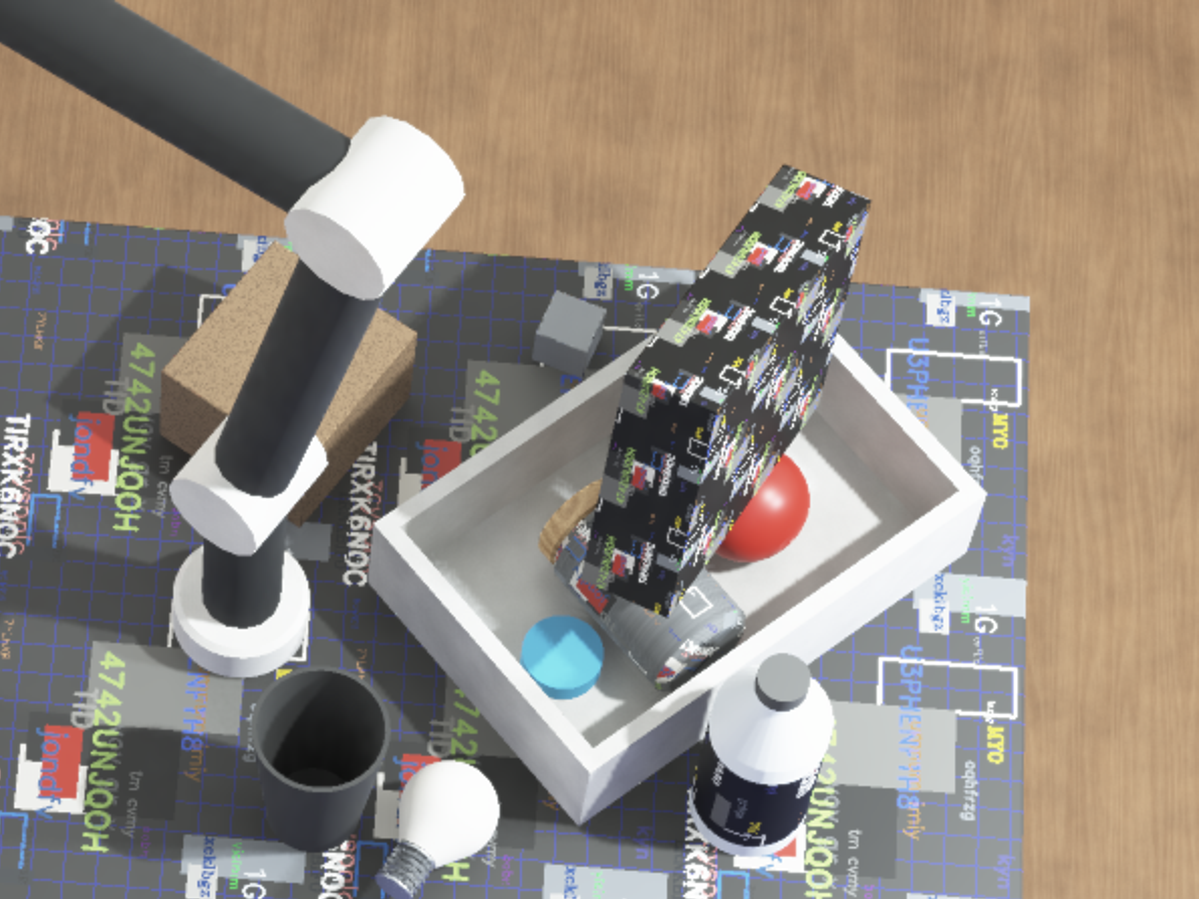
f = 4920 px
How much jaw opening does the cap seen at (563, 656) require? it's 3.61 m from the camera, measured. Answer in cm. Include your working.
Distance from the camera = 361.0 cm (given)
Endpoints: (534, 626), (592, 684)
Size in the image = √((592 − 534)² + (684 − 626)²) = 82 px
Actual size = distance from the camera × size in the image / focal length = 361.0 × 82 / 4920 = 6.0 cm
